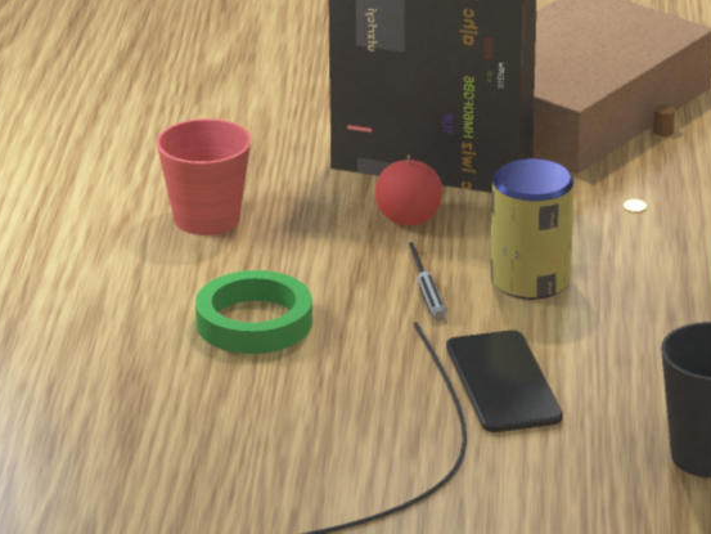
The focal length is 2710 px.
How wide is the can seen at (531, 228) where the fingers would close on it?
Looks like 0.07m.
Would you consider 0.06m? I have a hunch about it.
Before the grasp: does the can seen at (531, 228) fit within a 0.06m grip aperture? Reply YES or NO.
NO
